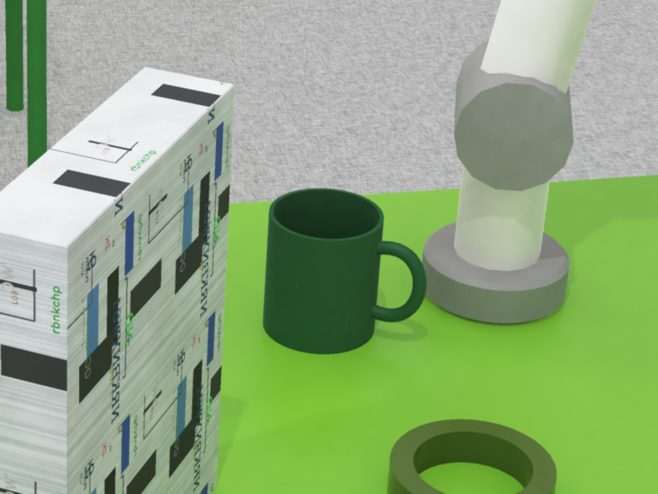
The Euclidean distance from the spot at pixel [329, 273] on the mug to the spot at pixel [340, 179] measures 1.764 meters.
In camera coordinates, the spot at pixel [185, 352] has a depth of 1.145 meters.
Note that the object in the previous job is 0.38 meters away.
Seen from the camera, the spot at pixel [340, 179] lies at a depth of 3.139 meters.
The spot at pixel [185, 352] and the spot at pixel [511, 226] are 0.377 meters apart.
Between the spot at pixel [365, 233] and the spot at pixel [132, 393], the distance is 0.343 meters.
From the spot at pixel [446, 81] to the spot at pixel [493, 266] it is 2.074 meters.
